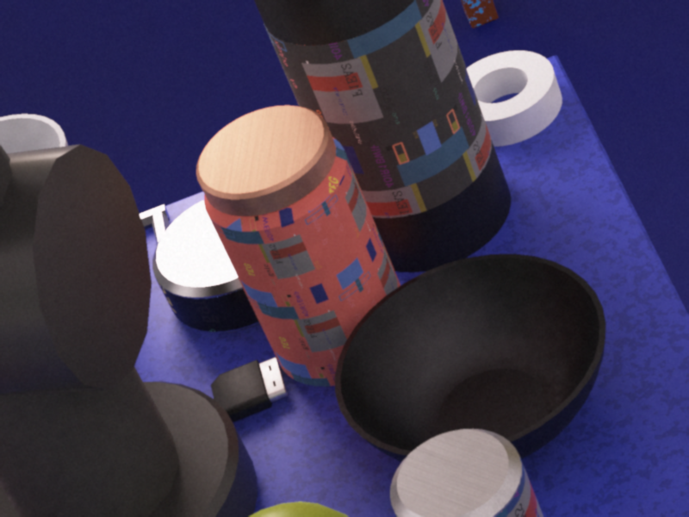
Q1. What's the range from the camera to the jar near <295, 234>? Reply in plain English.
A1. The distance from the camera to the jar near <295, 234> is 0.986 m.

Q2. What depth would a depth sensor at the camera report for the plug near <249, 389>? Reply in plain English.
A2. The z-distance from the camera to the plug near <249, 389> is 1.063 m.

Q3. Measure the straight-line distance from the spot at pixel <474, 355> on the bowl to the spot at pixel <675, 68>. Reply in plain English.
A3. The distance from the spot at pixel <474, 355> on the bowl to the spot at pixel <675, 68> is 1.408 m.

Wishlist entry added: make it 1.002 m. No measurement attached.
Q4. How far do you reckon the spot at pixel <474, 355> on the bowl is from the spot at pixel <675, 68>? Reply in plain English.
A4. As the crow flies, the spot at pixel <474, 355> on the bowl to the spot at pixel <675, 68> is 1.408 m.

